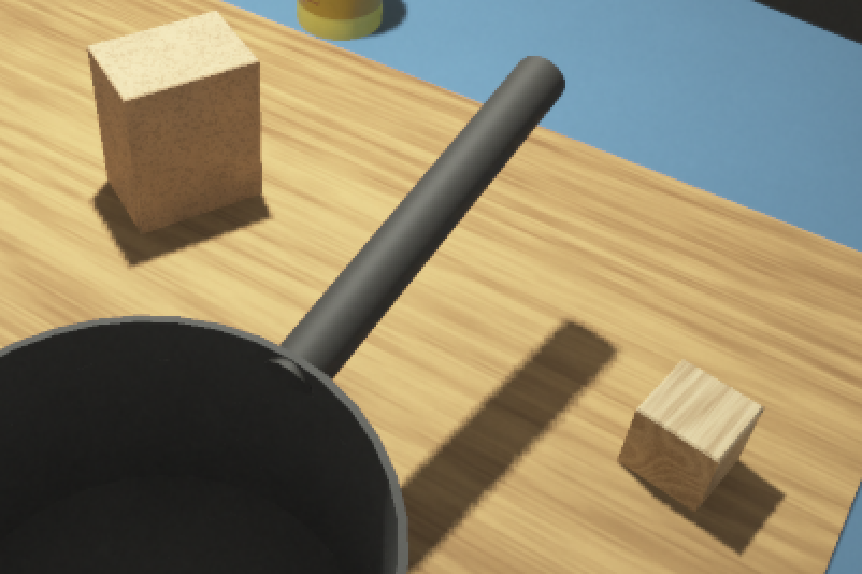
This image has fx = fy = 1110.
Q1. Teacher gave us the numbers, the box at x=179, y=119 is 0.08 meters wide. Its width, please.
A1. 0.08 meters.

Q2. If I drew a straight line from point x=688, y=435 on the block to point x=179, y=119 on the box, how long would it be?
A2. Roughly 0.26 meters.

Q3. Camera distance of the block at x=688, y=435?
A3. Roughly 0.424 meters.

